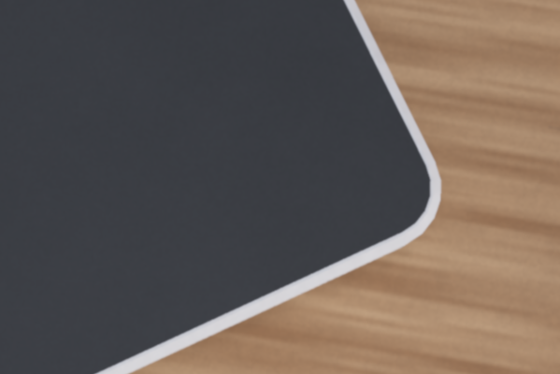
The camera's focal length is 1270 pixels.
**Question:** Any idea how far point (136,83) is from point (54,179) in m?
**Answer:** 0.022 m

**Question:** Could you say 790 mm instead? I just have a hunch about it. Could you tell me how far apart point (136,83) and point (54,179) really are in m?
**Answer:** 0.022 m

